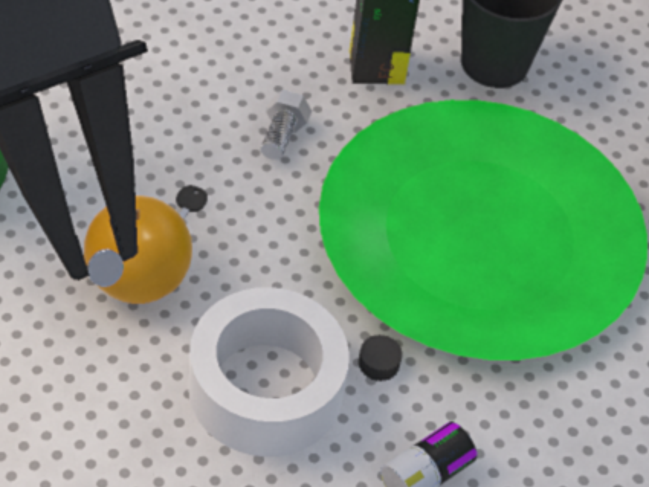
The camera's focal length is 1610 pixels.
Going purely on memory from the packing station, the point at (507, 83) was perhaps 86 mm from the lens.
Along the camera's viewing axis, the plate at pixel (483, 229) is 1285 mm out.
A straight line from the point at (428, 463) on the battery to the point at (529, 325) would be 159 mm long.
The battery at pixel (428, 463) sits 1121 mm from the camera.
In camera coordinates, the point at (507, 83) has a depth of 1380 mm.
